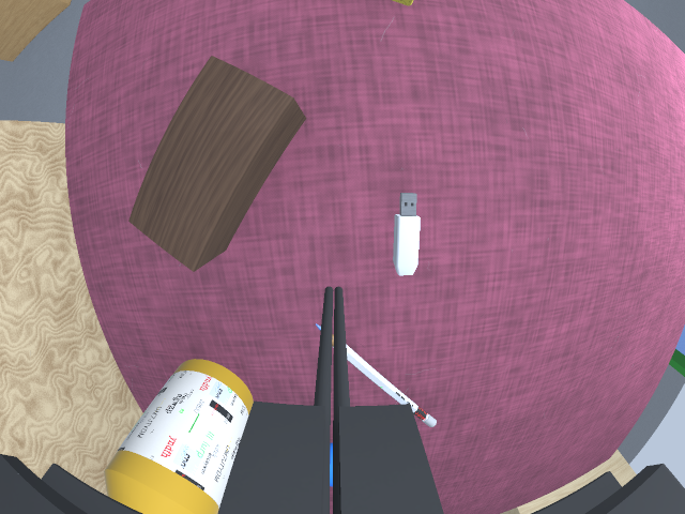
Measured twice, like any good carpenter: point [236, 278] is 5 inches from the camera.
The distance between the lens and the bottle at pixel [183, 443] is 3.4 inches.
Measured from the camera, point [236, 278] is 5 inches away.
